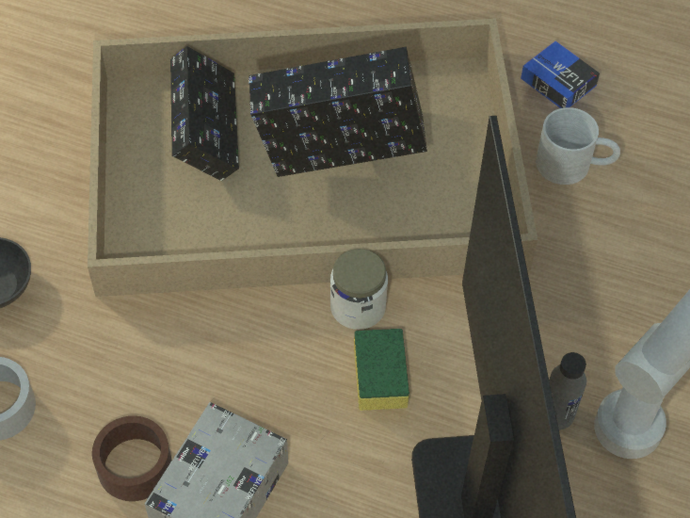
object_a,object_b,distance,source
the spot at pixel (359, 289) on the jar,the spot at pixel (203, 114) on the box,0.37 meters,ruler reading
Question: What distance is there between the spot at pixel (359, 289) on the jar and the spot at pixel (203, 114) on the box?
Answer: 0.37 meters.

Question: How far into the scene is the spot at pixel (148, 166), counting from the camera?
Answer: 1.94 meters.

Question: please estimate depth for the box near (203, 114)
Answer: 1.9 meters.

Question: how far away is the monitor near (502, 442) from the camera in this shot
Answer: 1.41 meters.

